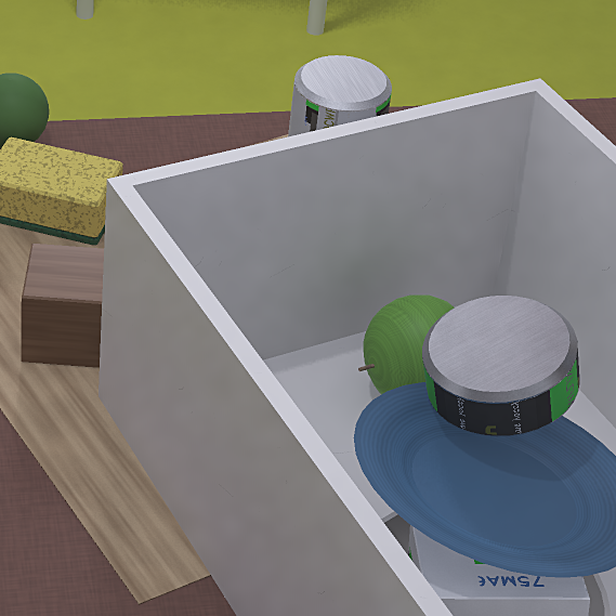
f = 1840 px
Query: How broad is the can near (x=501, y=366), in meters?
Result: 0.083 m
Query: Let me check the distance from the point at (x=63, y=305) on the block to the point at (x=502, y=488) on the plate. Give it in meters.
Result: 0.305 m
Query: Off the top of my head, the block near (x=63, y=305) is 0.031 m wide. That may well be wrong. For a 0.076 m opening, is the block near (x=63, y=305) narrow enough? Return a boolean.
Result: true
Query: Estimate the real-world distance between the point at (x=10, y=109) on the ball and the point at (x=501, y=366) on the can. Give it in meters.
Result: 0.471 m
